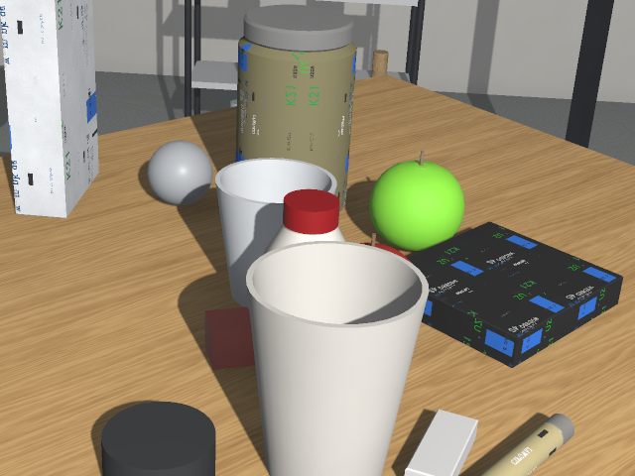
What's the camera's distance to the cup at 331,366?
45.6 centimetres
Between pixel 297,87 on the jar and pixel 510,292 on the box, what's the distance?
20.4 centimetres
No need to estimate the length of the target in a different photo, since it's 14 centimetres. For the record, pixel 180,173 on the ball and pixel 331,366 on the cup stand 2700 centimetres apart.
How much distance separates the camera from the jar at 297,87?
72.5 centimetres
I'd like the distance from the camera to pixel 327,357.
45.4 centimetres
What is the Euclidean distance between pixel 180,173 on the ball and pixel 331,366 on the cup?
That 2700 centimetres doesn't fit this picture. I'd estimate 34.6 centimetres.
